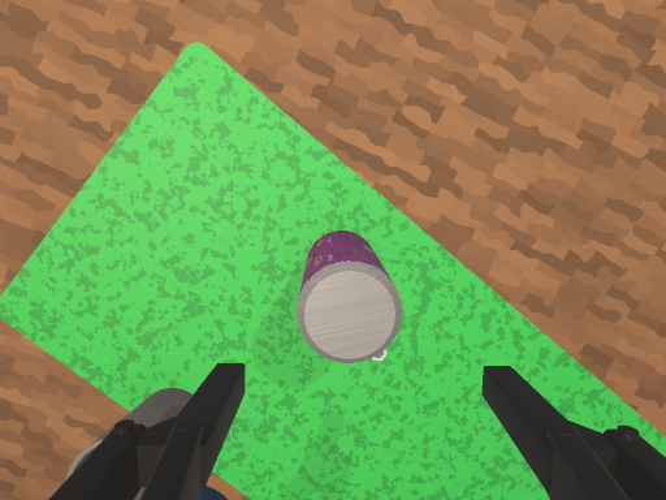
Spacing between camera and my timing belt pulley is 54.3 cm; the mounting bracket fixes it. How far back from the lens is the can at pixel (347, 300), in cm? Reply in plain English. The can at pixel (347, 300) is at a depth of 22.9 cm.
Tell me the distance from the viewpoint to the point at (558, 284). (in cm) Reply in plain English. The depth of the point at (558, 284) is 36.9 cm.
